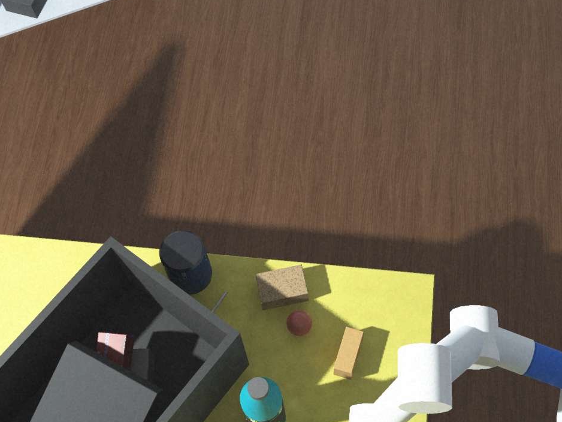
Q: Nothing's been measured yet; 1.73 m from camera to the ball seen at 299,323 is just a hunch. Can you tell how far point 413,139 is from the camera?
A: 2.45 m.
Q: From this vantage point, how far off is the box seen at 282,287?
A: 1.52 m.
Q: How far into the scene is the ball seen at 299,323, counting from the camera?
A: 1.49 m.
